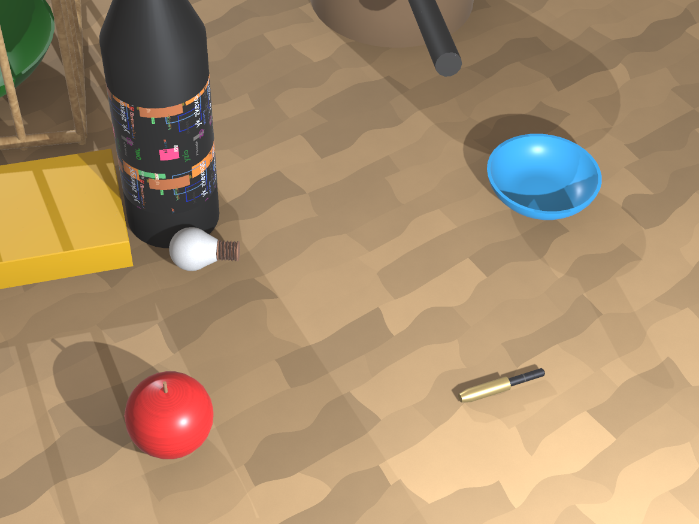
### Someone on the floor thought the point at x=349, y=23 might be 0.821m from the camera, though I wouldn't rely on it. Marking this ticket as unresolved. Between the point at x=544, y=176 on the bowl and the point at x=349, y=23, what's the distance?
0.254m

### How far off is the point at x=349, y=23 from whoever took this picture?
1.142m

